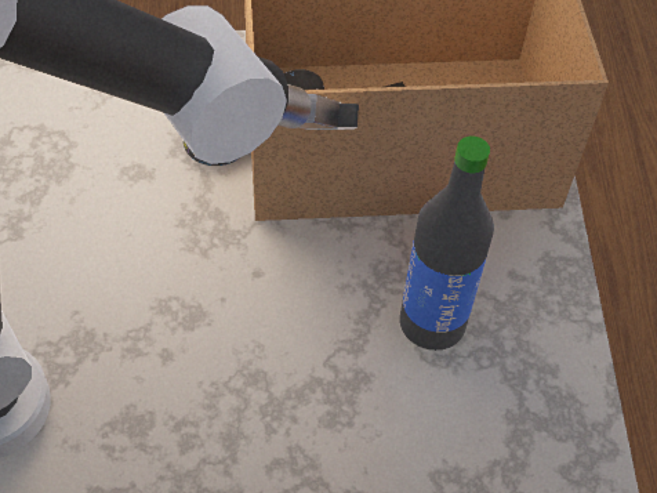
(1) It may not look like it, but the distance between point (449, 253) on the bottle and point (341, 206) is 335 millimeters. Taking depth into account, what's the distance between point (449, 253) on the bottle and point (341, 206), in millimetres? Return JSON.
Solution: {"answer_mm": 335}
